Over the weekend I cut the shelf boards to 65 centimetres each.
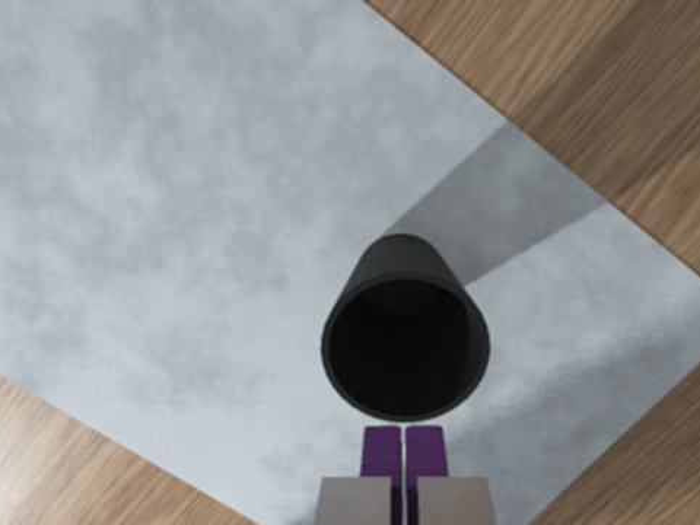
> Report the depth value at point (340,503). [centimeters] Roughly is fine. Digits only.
14
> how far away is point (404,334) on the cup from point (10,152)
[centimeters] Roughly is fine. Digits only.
21
